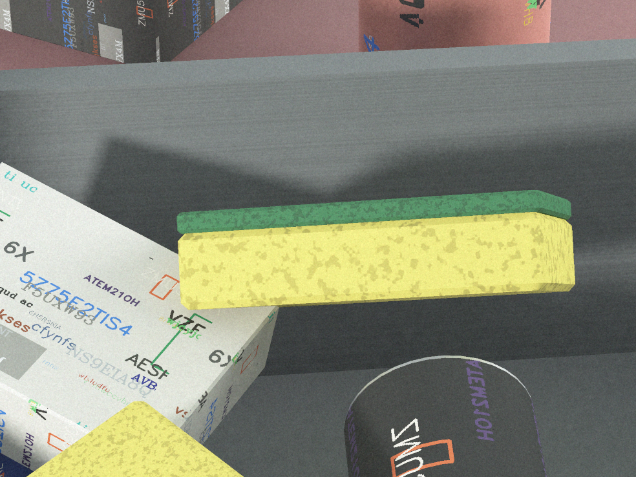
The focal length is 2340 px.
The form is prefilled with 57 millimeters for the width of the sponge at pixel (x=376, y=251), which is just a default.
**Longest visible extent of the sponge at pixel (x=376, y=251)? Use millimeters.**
117

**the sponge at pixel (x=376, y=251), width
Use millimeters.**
28

